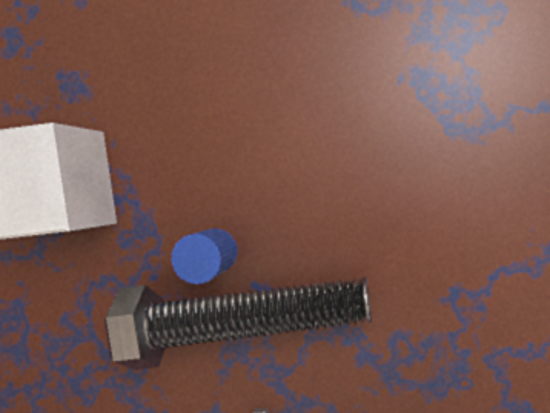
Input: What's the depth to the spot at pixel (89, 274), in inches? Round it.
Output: 11 inches
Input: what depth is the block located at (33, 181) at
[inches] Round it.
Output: 9 inches
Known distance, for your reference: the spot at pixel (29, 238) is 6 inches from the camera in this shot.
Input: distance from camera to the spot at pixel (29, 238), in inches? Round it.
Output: 6 inches
